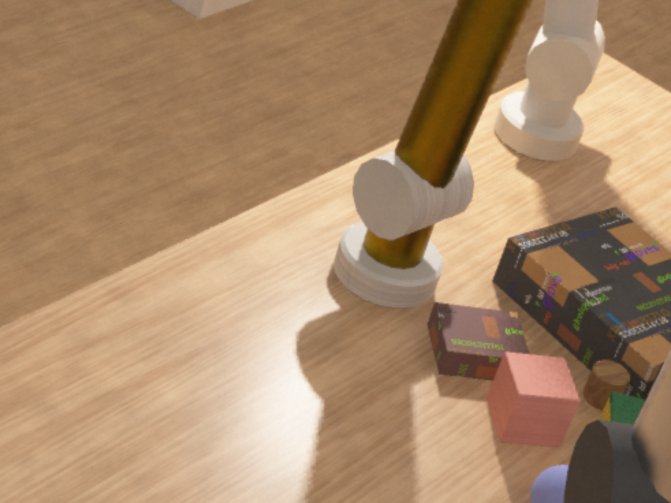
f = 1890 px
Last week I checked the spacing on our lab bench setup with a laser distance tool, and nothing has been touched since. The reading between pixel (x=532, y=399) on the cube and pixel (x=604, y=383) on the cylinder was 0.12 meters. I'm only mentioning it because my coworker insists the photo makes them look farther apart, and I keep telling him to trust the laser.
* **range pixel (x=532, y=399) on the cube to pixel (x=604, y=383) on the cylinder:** 0.12 meters
